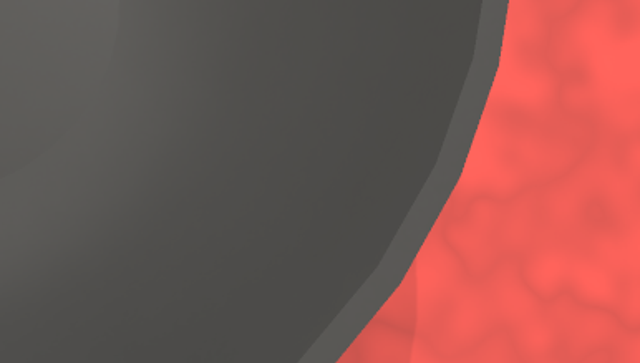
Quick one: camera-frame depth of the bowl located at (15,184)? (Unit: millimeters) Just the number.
127
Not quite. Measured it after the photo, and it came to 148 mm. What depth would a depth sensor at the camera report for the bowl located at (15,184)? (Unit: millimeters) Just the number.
148
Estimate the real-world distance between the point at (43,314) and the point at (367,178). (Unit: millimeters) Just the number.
56
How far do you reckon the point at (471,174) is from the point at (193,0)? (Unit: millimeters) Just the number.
61
